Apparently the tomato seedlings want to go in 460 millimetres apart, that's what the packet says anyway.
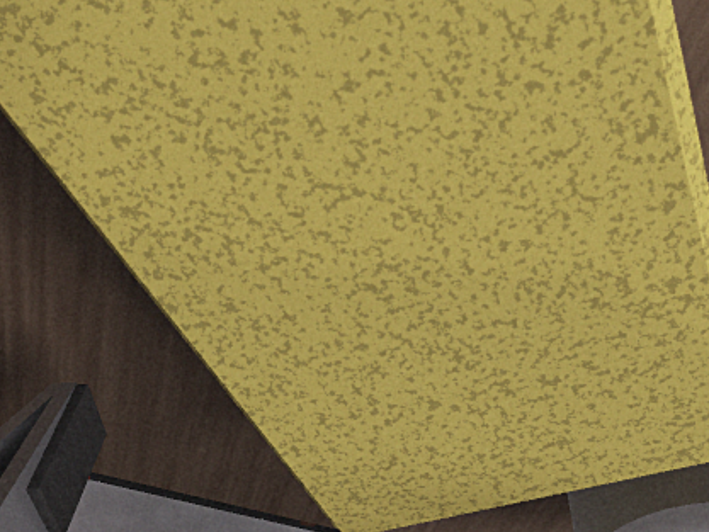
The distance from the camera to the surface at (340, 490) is 103 millimetres.
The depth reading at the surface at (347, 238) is 77 millimetres.
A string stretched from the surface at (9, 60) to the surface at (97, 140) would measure 10 millimetres.
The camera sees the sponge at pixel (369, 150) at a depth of 70 millimetres.
